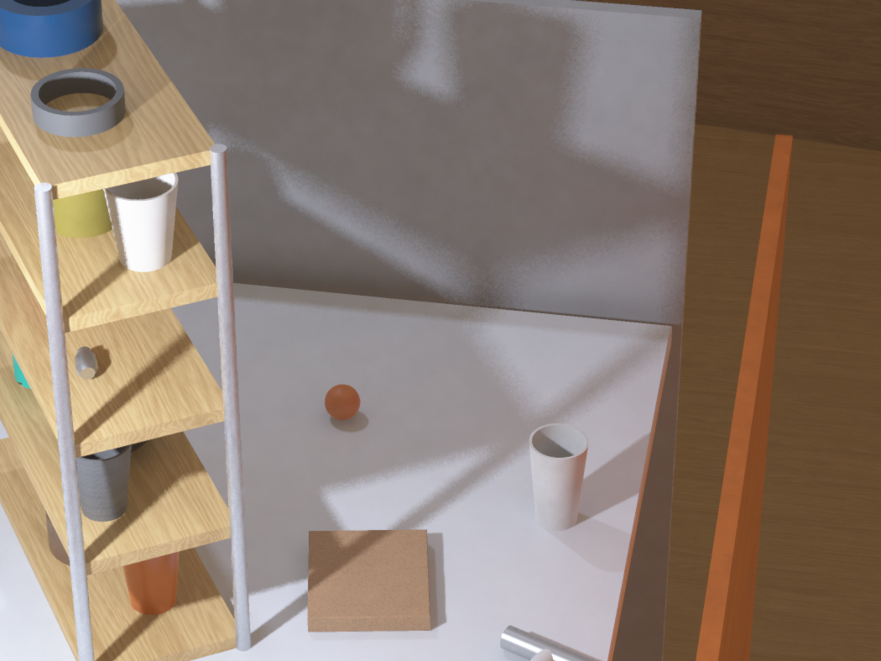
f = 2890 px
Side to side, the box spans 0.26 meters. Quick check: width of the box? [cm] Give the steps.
Real size = 26.0 cm, as given
There's nothing to calculate: the width is 26.0 cm.
